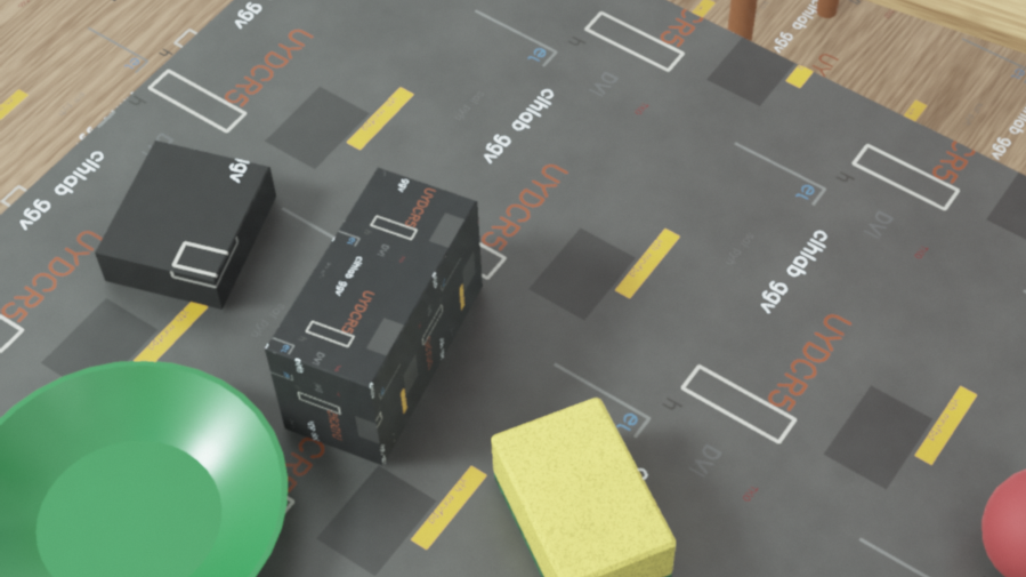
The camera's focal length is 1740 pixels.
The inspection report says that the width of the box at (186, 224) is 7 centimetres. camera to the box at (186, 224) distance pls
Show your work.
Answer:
Real span ≈ 7.0 cm (your figure)
Opposite edges: (126, 194), (248, 253)
Span in pixels = √((248 - 126)² + (253 - 194)²) = 136 px
Depth = focal length × real span / span in pixels = 1740 × 7.0 / 136 = 89.6 cm
